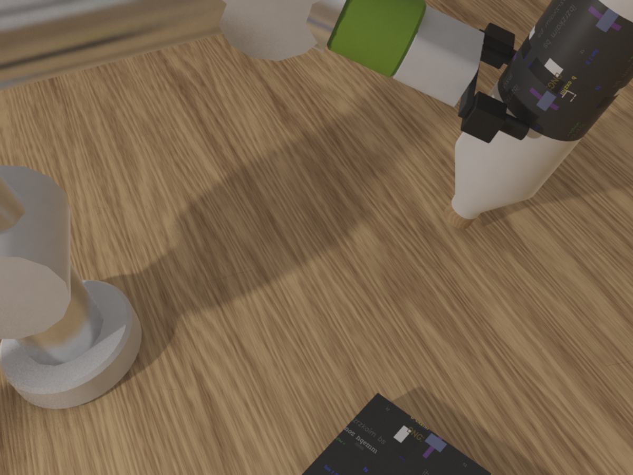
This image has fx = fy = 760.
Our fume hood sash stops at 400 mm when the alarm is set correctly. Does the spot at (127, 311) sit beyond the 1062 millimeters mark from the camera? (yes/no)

No

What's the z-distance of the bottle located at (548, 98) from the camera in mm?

602 millimeters

